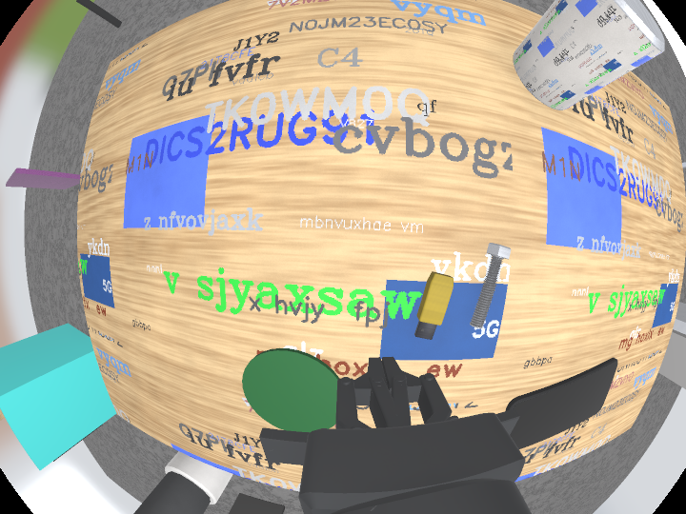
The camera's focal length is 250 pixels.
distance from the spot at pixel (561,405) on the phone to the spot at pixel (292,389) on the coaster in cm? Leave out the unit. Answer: 25.4
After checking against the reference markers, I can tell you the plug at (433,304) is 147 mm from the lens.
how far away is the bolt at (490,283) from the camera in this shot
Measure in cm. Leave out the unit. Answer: 14.2
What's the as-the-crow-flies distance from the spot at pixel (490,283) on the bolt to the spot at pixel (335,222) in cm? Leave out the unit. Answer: 10.8
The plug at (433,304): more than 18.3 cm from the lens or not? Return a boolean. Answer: False
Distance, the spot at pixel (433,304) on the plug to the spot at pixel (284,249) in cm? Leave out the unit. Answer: 10.3
